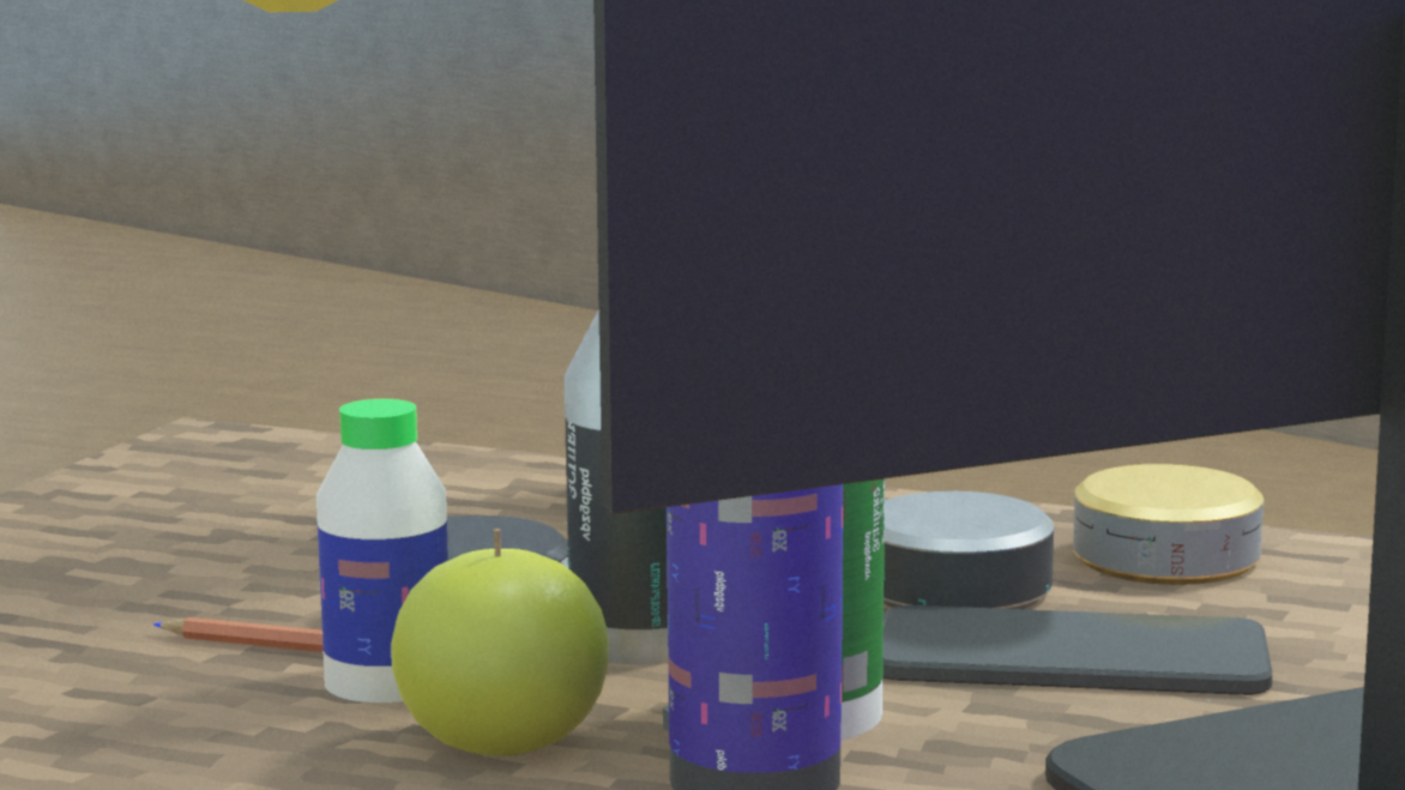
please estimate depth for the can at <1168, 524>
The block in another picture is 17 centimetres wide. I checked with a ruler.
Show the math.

True span ≈ 8.3 cm
Edges: (1074, 521), (1261, 528)
Span in the image = √((1261 − 1074)² + (528 − 521)²) = 187 px
Focal length ≈ 2710 px
Distance from the camera = focal length × true span ÷ span in the image = 2710 × 8.3 ÷ 187 = 120.3 cm
